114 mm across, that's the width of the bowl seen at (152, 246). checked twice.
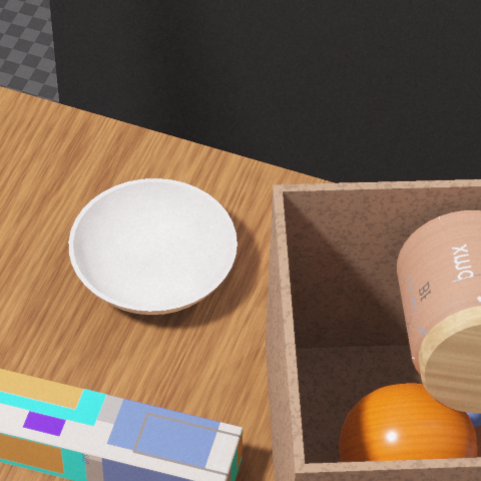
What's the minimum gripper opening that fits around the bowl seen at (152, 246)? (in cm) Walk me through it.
True size = 11.4 cm (your figure)
Answer: 11.4 cm
